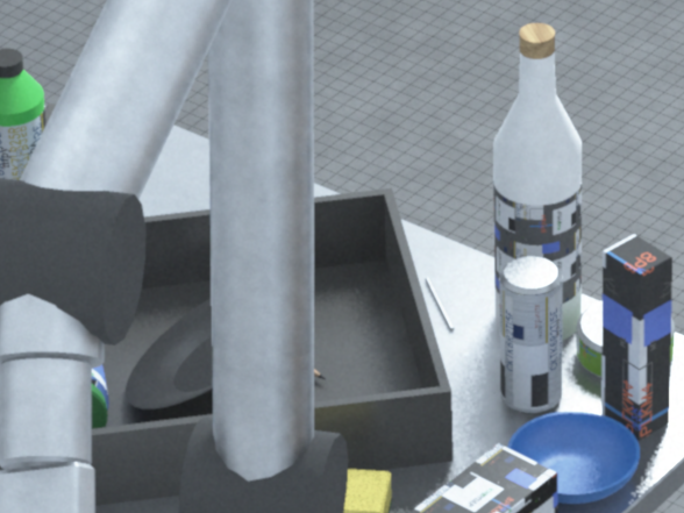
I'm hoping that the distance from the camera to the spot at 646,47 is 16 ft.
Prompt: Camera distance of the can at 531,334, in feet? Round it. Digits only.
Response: 12

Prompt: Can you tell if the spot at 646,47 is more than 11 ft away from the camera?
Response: Yes.

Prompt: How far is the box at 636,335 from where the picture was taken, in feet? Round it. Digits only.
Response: 12

